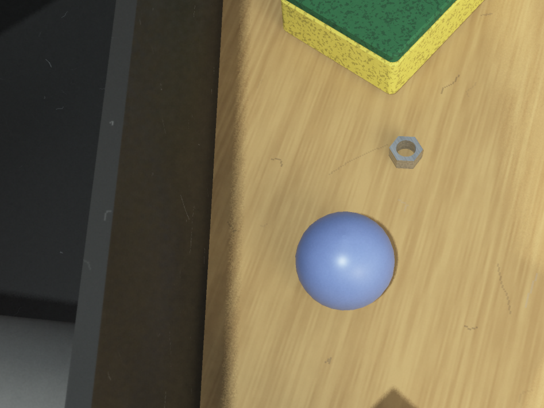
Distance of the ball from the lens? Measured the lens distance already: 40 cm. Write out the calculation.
Distance ≈ 40.0 cm (from the question)
No estimate is needed, so the answer is 40.0 cm.
